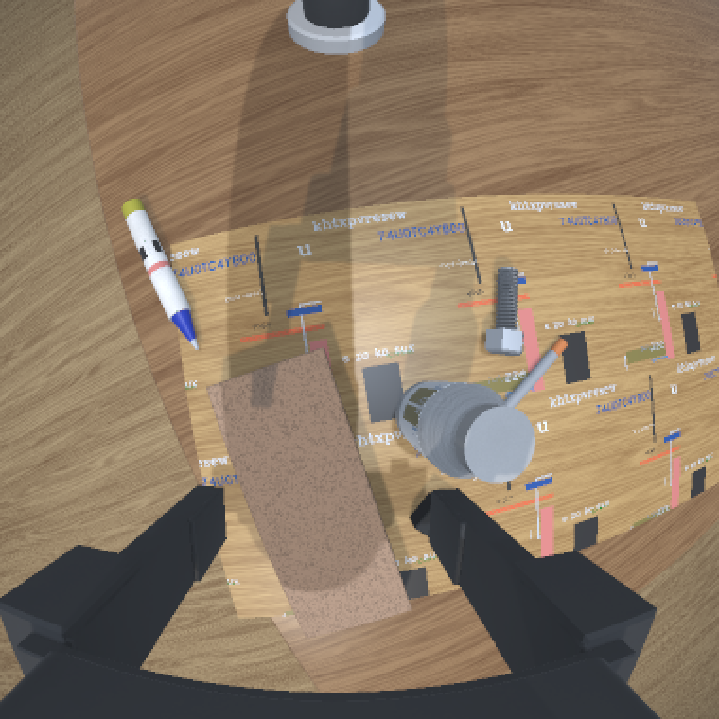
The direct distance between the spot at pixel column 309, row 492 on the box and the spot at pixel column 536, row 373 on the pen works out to 17.5 centimeters.
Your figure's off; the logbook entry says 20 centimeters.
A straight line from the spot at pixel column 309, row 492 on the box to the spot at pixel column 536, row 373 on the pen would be 20 centimeters long.
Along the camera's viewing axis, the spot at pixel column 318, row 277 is 30.2 centimeters out.
